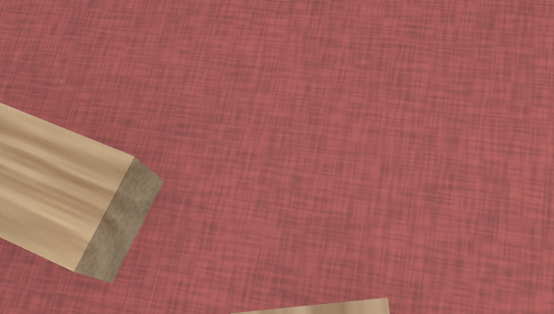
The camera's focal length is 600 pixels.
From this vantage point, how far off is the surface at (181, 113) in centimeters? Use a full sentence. Along the camera's viewing axis, the surface at (181, 113) is 23 centimeters out.
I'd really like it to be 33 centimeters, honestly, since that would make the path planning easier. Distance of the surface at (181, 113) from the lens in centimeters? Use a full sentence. Along the camera's viewing axis, the surface at (181, 113) is 23 centimeters out.
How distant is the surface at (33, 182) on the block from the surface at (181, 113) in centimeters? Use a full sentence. The direct distance between the surface at (33, 182) on the block and the surface at (181, 113) works out to 5.9 centimeters.
